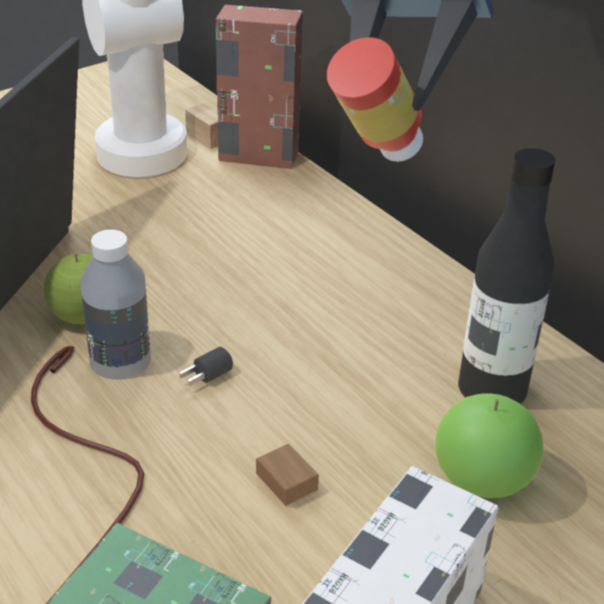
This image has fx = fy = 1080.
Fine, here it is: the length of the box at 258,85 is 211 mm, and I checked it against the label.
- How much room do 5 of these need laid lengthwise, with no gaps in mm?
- 1055 mm
